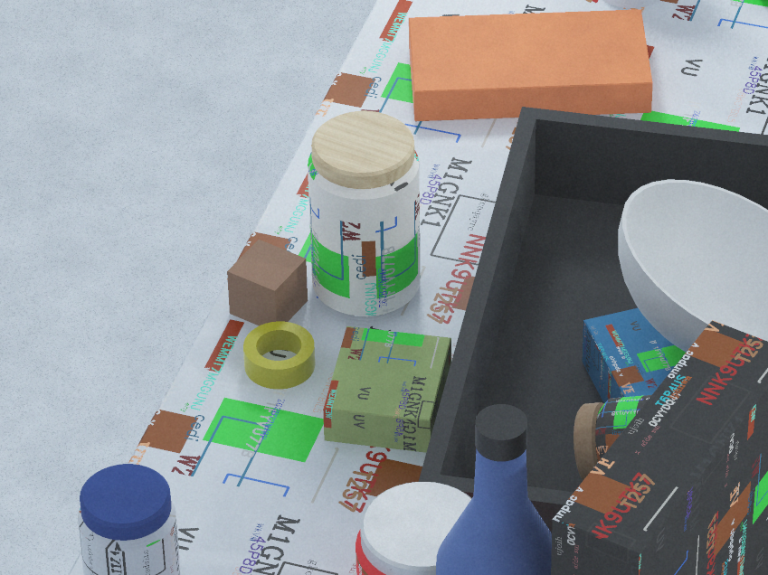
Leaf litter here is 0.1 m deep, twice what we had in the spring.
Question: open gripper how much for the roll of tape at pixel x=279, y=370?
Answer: That'd be about 0.05 m.

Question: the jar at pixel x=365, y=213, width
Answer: 0.08 m

